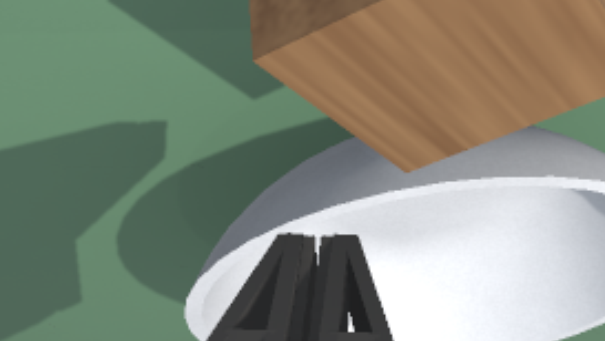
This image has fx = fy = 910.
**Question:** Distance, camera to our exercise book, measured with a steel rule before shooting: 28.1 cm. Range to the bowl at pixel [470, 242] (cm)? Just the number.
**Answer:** 20.4

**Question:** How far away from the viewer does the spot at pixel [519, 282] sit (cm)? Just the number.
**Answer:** 20.5

